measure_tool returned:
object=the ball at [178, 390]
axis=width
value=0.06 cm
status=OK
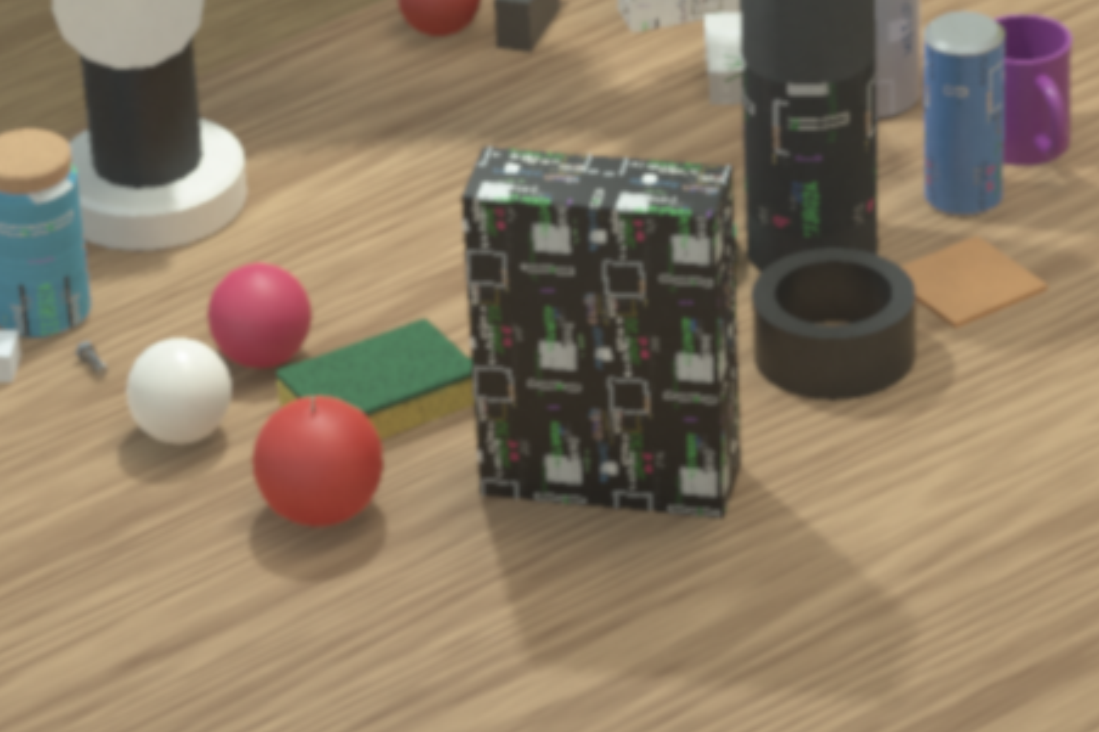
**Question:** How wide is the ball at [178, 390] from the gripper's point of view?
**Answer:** That 0.06 cm doesn't fit this picture. I'd estimate 0.06 m.

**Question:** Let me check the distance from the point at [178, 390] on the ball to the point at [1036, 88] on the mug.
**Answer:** ~0.65 m

